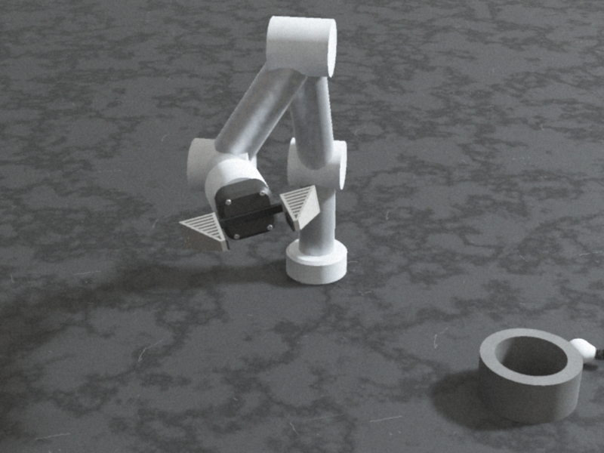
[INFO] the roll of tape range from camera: 39.5 inches
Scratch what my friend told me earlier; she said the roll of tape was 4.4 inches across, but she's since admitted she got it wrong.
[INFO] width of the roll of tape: 4.1 inches
